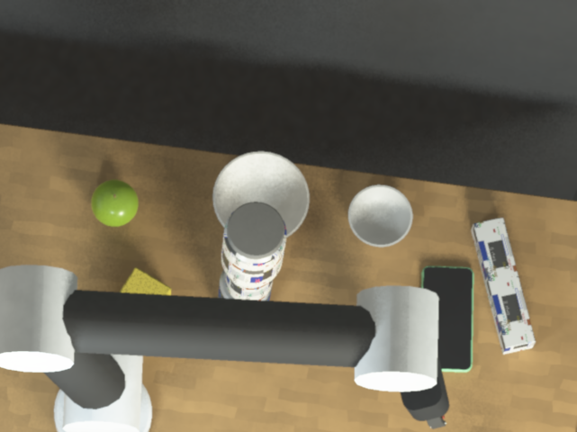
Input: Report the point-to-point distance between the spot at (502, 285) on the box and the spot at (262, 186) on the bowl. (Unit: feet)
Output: 1.2
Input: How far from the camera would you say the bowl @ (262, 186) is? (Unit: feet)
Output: 17.3
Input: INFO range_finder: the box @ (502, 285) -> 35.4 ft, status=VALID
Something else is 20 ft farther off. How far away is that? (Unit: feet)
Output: 55.4
